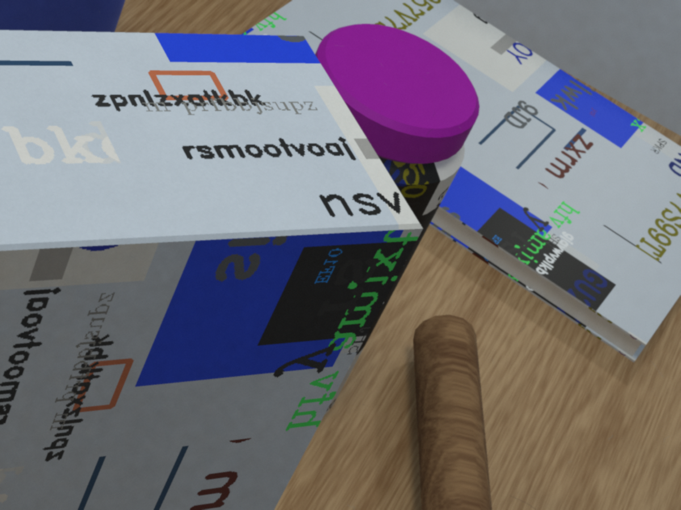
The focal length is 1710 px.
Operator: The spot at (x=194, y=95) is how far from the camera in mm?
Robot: 353
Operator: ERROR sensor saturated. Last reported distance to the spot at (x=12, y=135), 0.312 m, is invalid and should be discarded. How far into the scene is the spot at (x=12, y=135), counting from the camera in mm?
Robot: 324
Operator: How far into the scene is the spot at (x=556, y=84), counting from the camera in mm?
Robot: 849
